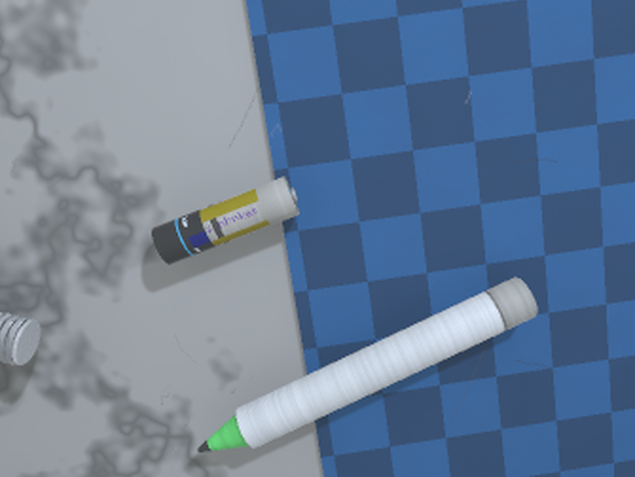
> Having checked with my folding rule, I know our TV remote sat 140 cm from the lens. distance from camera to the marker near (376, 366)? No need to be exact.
19 cm
